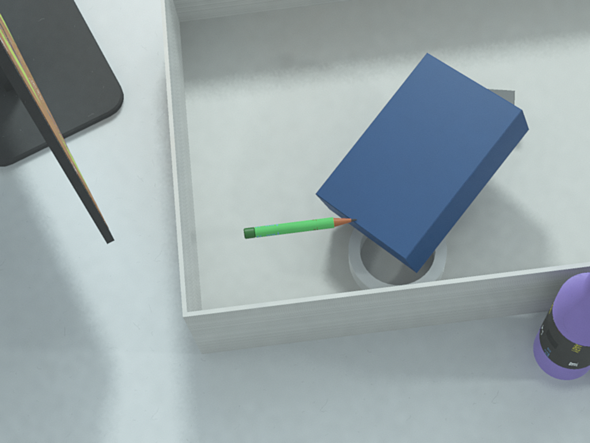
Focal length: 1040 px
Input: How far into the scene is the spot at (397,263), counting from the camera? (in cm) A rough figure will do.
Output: around 107 centimeters
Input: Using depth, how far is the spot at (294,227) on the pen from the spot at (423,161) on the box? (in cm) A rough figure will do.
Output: around 14 centimeters
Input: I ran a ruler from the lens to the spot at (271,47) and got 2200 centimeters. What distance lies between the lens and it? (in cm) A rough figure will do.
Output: 2200 centimeters can't be right. It looks like about 118 centimeters.
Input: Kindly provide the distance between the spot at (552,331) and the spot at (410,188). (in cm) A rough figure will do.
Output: around 19 centimeters
